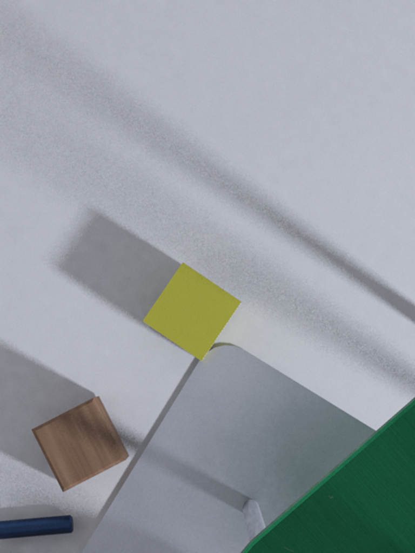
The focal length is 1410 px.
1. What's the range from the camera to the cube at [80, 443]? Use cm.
64.3
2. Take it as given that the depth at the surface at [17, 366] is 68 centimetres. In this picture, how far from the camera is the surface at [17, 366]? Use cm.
68
